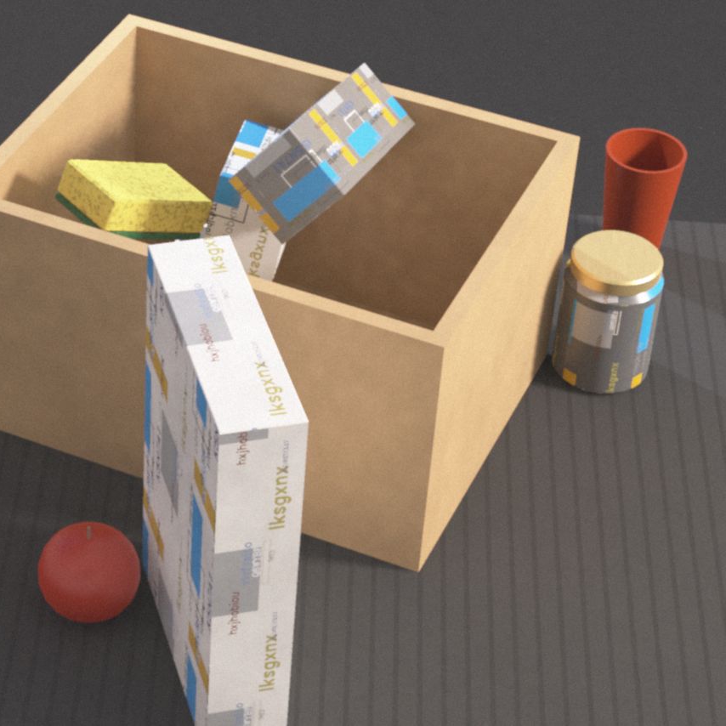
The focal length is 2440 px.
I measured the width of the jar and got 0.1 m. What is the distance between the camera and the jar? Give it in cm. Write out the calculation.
Physical span = 10.0 cm (from the question)
Endpoints: (560, 304), (656, 320)
Apparent span = √((656 − 560)² + (320 − 304)²) = 97 px
Depth = focal length × physical span / apparent span = 2440 × 10.0 / 97 = 251.5 cm
